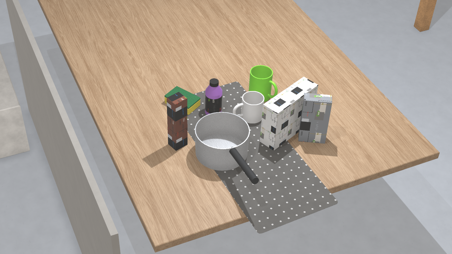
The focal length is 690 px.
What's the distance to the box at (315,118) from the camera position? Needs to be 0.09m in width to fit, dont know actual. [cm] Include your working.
True size: about 8.9 cm
Opposite edges: (300, 116), (328, 120)
Apparent size = sqrt((328 - 300)^2 + (120 - 116)^2) = 28 px
Distance = focal length * true size / apparent size = 690 * 8.9 / 28 = 219.3 cm
